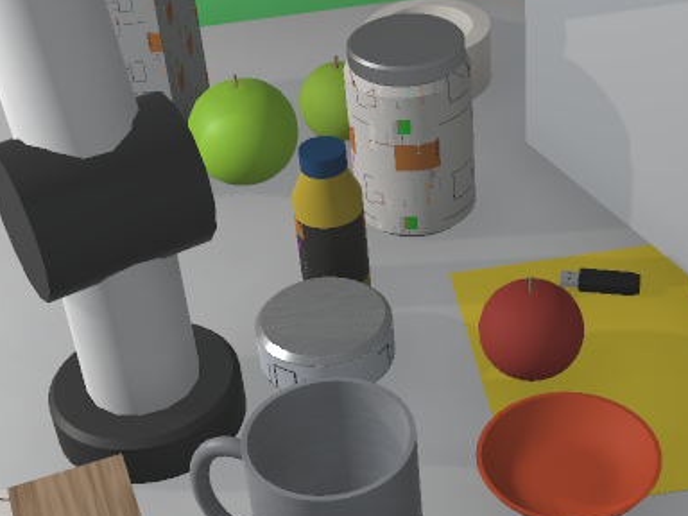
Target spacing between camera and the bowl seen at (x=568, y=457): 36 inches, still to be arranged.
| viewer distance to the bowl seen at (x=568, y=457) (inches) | 30 |
